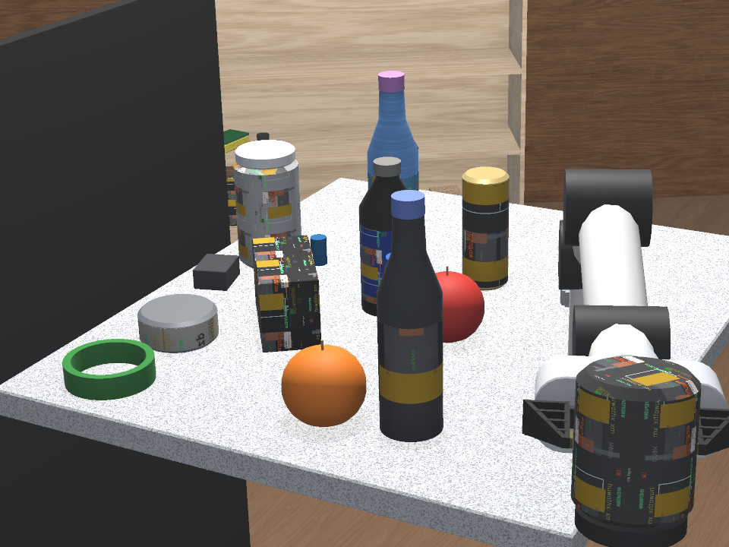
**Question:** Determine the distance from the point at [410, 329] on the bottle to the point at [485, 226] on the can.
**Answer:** 0.36 metres

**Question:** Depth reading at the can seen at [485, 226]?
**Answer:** 1.65 metres

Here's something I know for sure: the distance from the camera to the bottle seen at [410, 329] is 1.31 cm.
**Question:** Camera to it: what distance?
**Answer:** 1.31 cm can't be right. It looks like about 1.31 metres.

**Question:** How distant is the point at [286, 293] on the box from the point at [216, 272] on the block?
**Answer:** 0.19 metres

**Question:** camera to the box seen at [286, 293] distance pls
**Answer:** 1.52 metres

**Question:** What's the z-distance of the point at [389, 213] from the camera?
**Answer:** 1.57 metres

